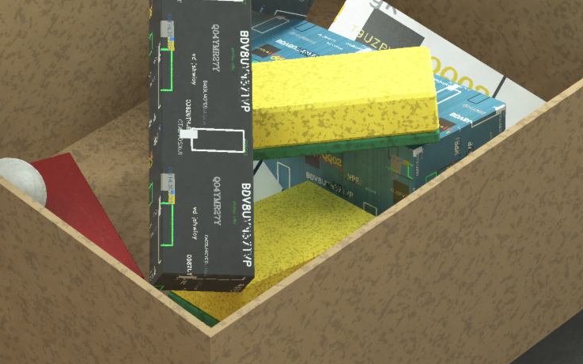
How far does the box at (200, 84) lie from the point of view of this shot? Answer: approx. 1.3 m
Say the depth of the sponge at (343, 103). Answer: approx. 1.34 m
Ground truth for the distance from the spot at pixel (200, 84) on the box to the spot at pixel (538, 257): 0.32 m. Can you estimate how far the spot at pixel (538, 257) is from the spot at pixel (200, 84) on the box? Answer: 0.32 m
